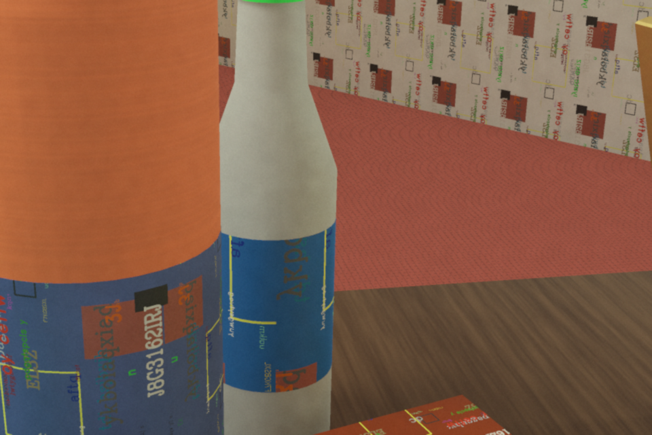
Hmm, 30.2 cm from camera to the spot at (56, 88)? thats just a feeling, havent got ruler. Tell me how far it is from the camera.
27.5 cm.
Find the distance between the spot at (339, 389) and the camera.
54.7 cm.
